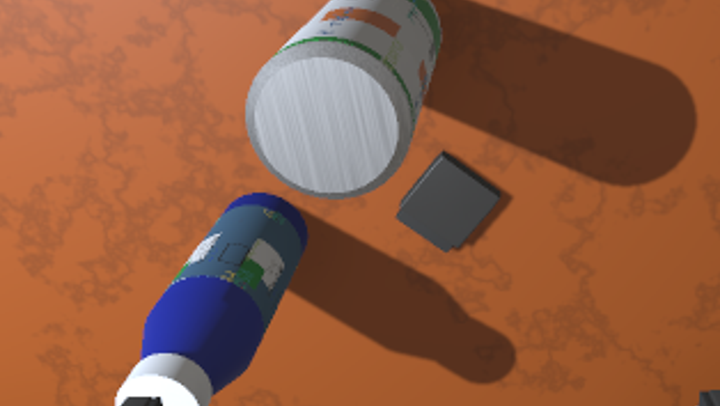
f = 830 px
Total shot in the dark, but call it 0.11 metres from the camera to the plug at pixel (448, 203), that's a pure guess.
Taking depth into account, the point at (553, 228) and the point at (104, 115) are 0.23 metres apart.
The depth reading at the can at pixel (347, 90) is 0.26 metres.
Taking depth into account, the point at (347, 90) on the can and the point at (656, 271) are 0.23 metres apart.
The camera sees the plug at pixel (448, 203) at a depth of 0.4 metres.
